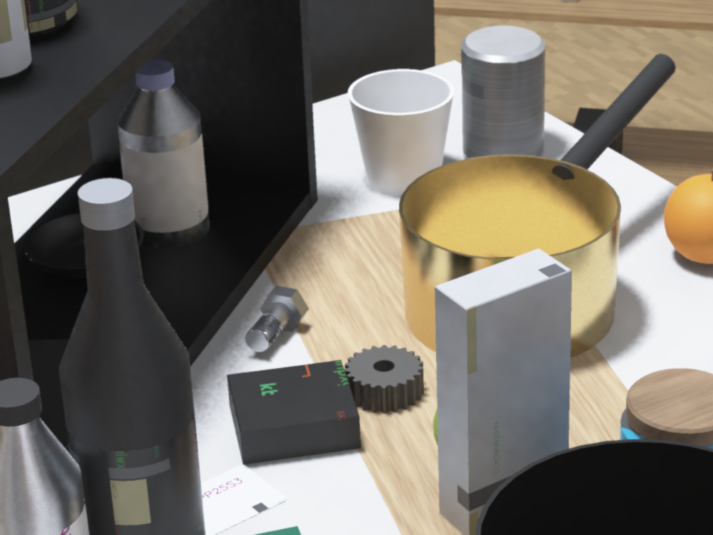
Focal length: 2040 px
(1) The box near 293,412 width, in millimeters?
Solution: 86 millimetres.
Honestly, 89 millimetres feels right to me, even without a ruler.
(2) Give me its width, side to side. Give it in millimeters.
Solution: 86 millimetres.
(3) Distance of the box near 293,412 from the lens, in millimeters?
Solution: 1432 millimetres.
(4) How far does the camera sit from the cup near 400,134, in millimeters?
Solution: 1728 millimetres.
